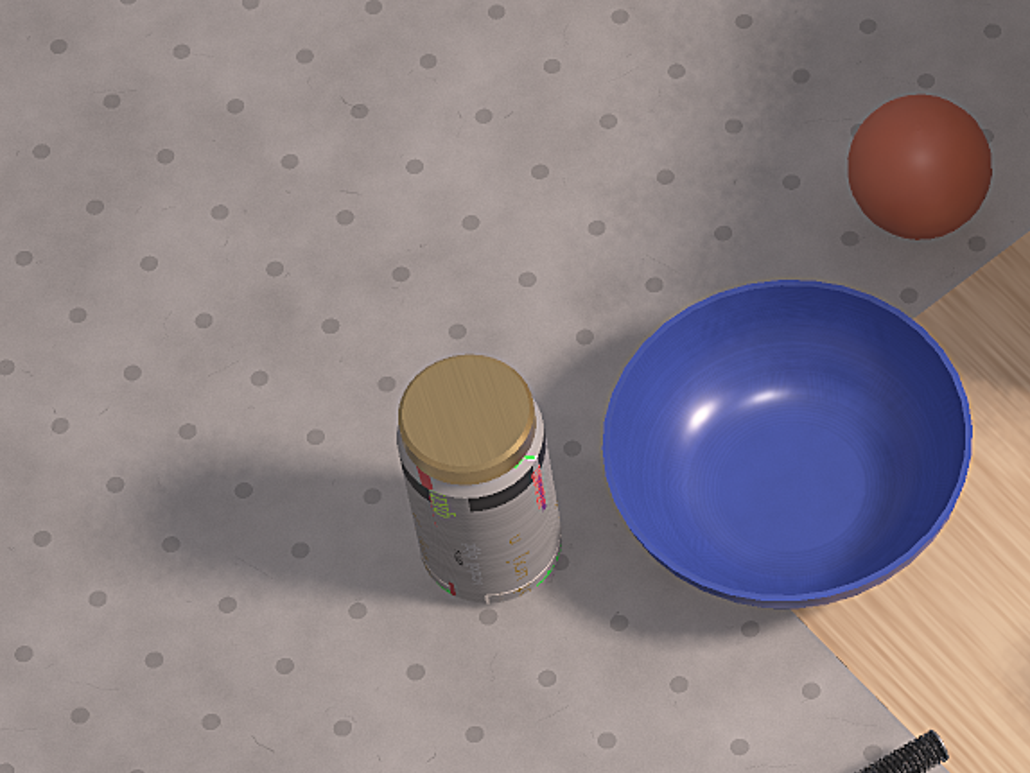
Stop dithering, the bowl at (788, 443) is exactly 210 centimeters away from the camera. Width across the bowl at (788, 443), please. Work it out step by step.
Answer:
Distance from the camera = 210.0 cm (your figure)
Edges: (603, 443), (971, 443)
Apparent span = 971 - 603 = 368 px
Focal length ~ 5730 px
True span = distance from the camera * apparent span / focal length = 210.0 * 368 / 5730 = 13.5 cm
